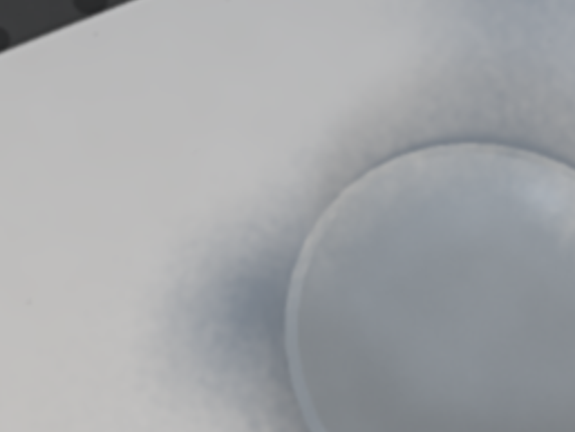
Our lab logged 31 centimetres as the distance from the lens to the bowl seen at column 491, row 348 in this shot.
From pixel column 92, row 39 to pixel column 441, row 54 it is 13.4 centimetres.
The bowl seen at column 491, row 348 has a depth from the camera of 31 centimetres.
